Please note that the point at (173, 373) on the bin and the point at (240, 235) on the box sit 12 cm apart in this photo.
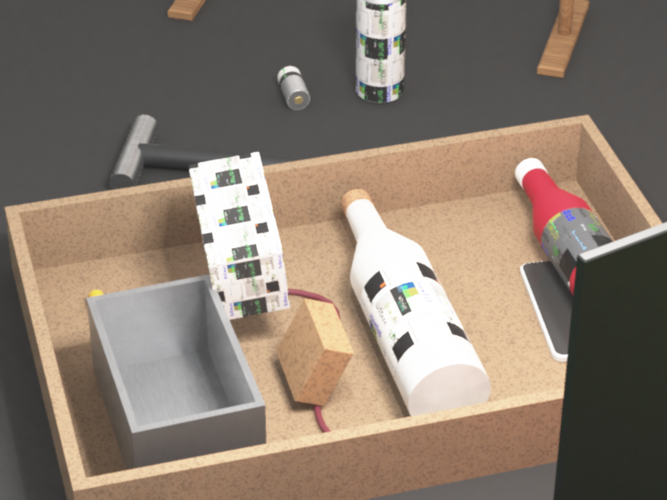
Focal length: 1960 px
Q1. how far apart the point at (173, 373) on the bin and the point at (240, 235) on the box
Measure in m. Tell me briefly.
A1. 0.12 meters, going by the figure you gave.

